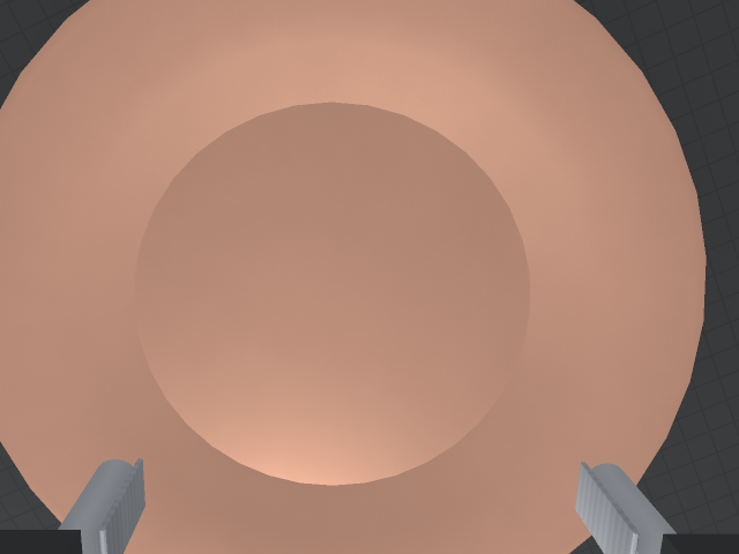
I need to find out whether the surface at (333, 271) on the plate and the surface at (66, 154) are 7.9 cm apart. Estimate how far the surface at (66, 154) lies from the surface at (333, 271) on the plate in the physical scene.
Going straight from the surface at (333, 271) on the plate to the surface at (66, 154) covers 10 cm.

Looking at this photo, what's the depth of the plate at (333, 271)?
The distance between the lens and the plate at (333, 271) is 23.6 cm.

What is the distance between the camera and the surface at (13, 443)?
The range from the camera to the surface at (13, 443) is 22.5 cm.

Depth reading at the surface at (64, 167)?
The scene depth at the surface at (64, 167) is 21.2 cm.

